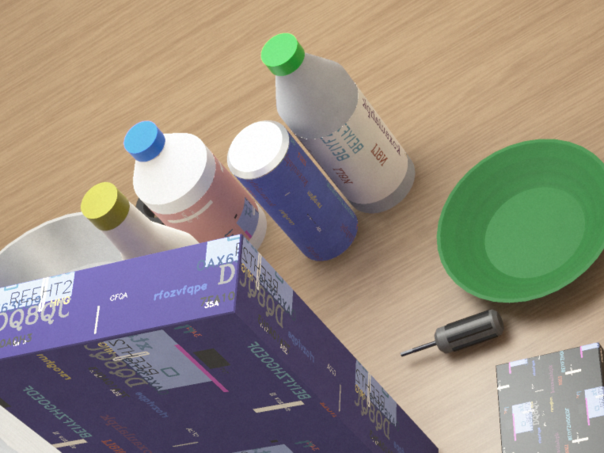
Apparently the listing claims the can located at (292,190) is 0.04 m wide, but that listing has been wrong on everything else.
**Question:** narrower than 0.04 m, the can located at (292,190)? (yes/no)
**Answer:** No

